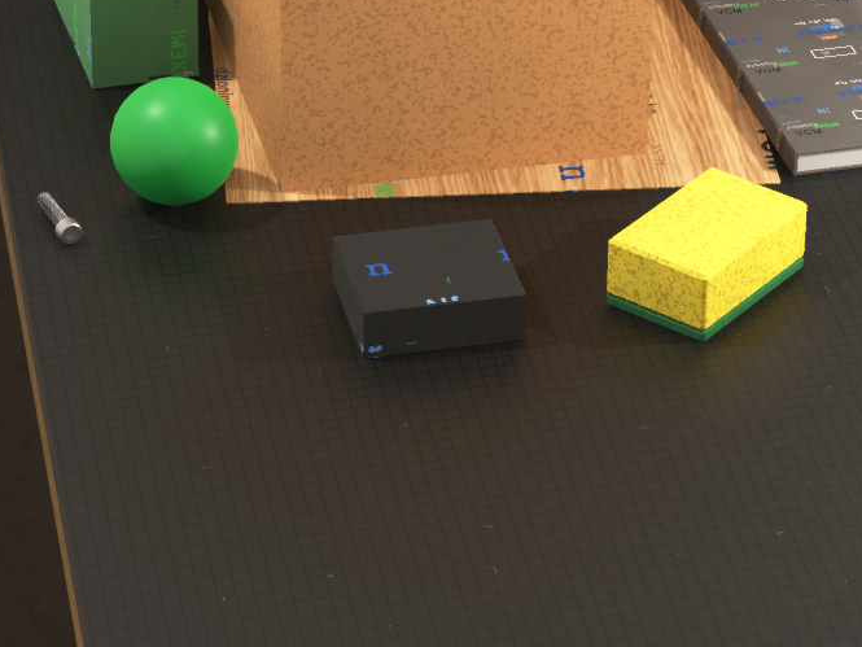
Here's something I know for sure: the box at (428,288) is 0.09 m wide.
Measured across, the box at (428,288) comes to 0.09 m.
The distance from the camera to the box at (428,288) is 2.21 m.
